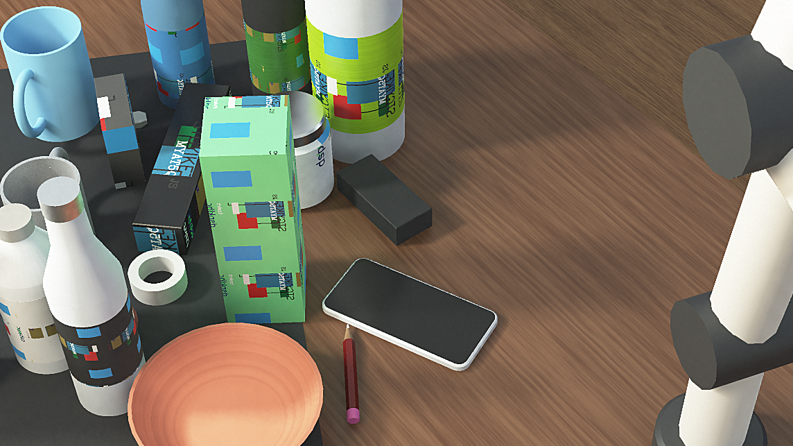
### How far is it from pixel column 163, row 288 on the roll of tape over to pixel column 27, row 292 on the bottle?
about 14.3 cm

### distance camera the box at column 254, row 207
about 108.6 cm

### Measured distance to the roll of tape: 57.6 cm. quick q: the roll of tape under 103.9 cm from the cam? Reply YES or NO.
YES

